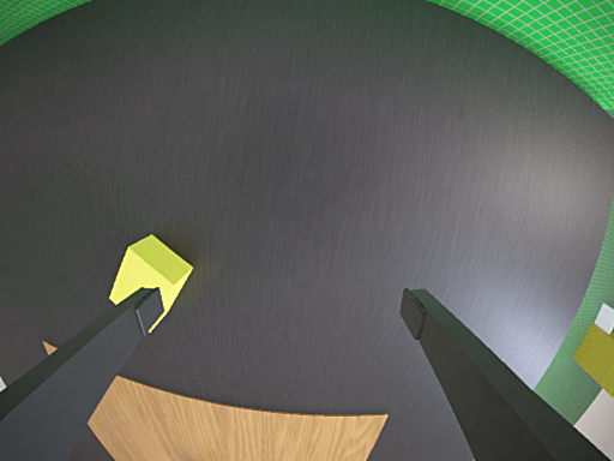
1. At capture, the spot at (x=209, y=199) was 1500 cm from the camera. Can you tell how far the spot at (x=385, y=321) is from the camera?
Approximately 17.1 cm
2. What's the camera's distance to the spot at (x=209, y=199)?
About 15.2 cm, going by the photo. Is 1500 cm a typo?
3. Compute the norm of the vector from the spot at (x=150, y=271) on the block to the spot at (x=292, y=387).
Approximately 13.7 cm
